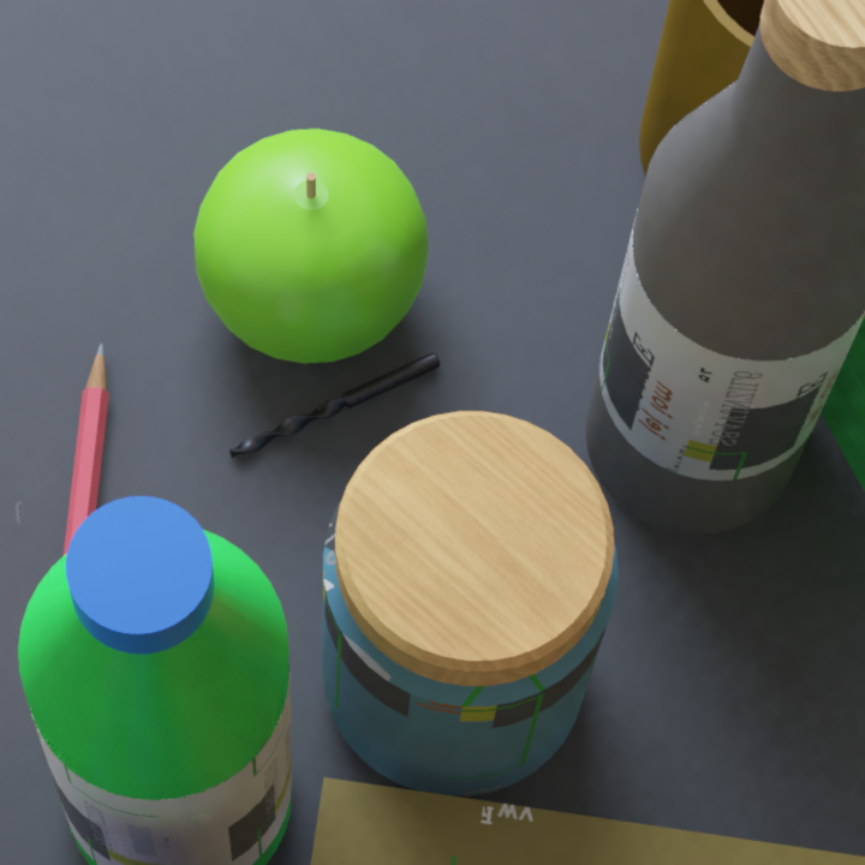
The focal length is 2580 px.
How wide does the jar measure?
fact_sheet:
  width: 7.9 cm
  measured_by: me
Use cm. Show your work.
True span = 7.9 cm, as given
Answer: 7.9 cm
